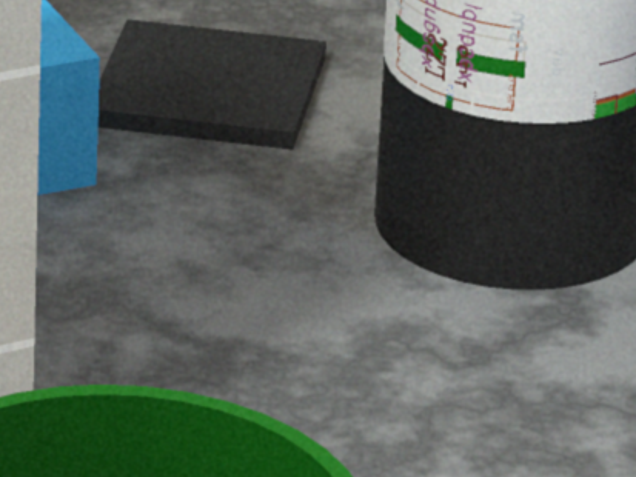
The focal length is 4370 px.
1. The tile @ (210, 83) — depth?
~99.6 centimetres
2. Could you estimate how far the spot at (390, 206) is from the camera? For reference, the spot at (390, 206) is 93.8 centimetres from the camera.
93.8 centimetres
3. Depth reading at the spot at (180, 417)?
~67.6 centimetres
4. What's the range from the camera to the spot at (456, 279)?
~93 centimetres
